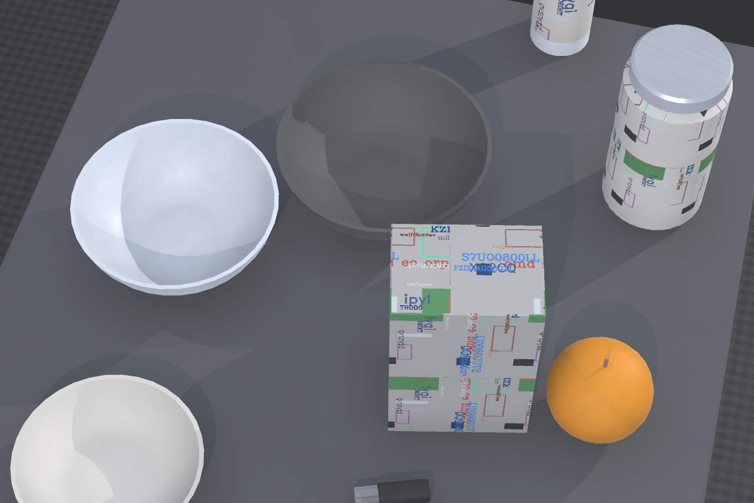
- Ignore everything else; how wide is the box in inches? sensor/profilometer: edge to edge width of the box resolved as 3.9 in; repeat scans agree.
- 3.9 in.
